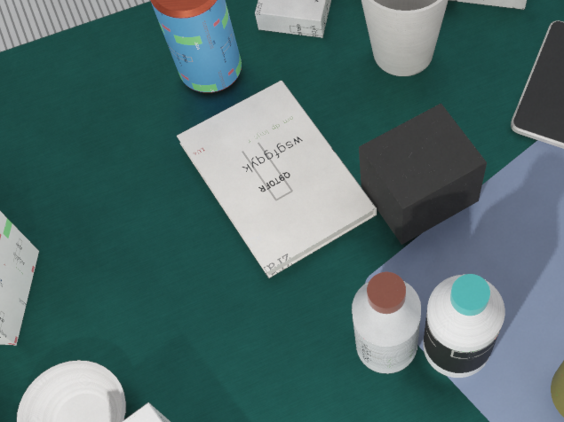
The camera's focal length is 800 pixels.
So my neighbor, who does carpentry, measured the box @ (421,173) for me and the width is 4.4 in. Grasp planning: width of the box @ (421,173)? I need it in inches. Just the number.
4.4
